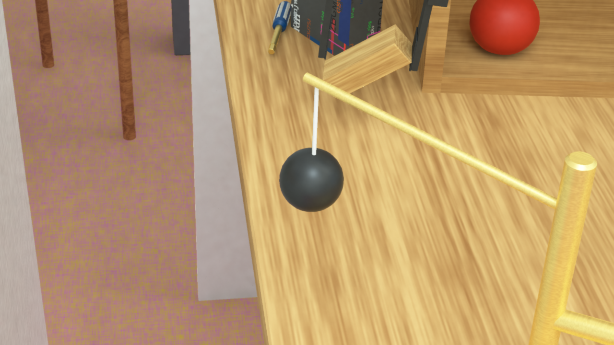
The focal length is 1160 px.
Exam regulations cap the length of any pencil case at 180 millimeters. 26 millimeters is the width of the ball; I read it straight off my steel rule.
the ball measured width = 26 millimeters
